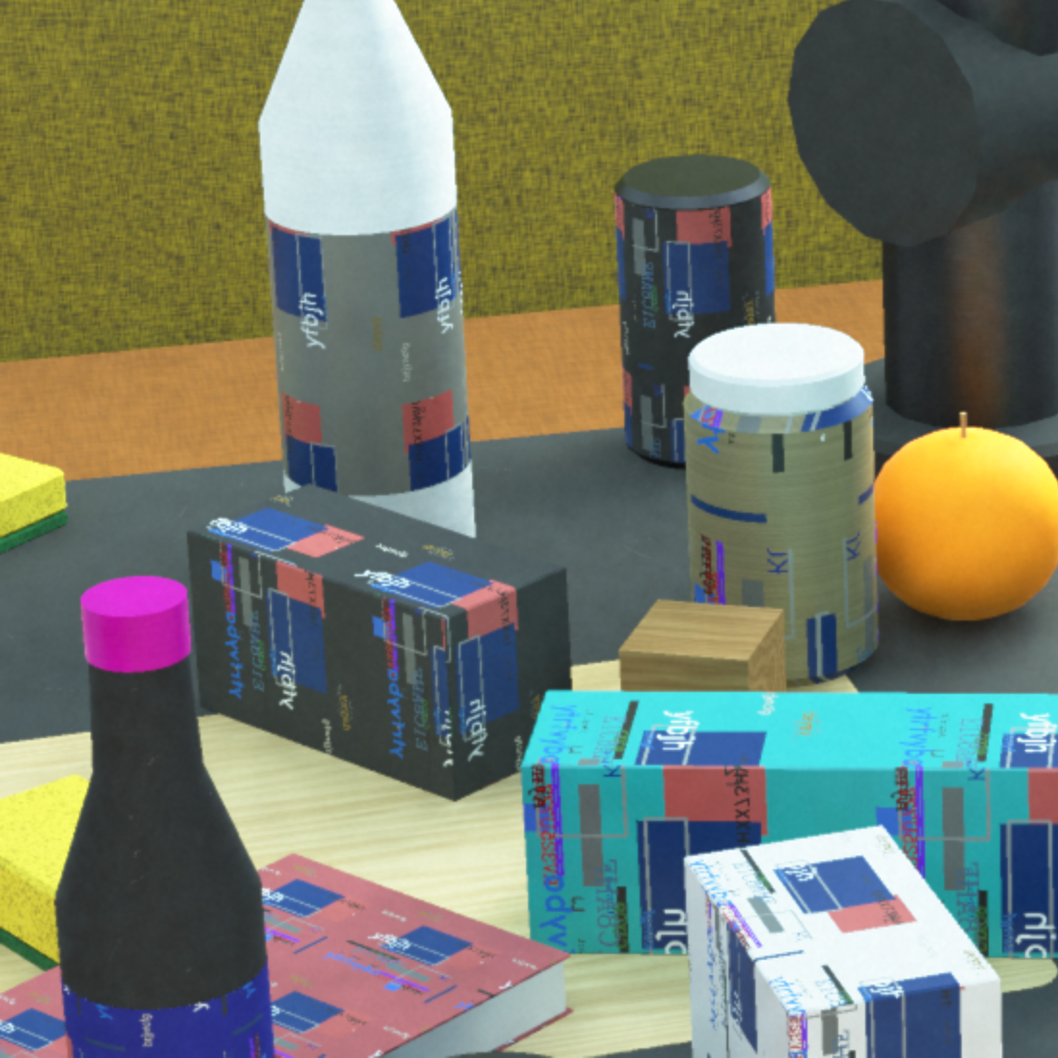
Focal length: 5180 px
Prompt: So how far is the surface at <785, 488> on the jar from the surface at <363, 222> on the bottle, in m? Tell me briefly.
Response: Roughly 0.21 metres.

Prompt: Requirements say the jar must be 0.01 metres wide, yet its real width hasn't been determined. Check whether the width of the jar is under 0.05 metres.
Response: Nope.

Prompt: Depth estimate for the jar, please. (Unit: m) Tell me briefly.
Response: Depth: 1.94 metres.

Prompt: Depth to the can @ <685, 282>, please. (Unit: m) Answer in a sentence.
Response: I'd say 2.16 metres.

